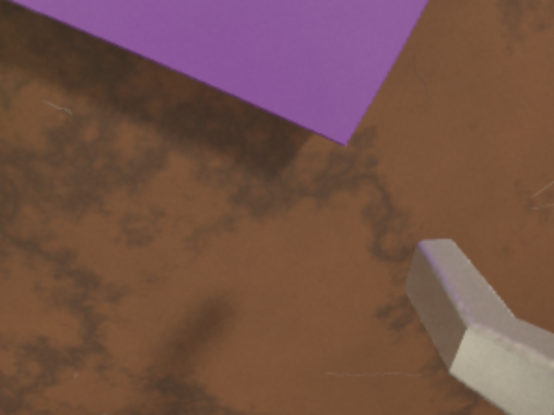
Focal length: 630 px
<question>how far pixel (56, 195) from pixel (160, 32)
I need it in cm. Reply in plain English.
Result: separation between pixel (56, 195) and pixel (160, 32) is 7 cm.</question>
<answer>It's 7 cm.</answer>
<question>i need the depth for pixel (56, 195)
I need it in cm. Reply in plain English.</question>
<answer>The camera is 18.3 cm from pixel (56, 195).</answer>
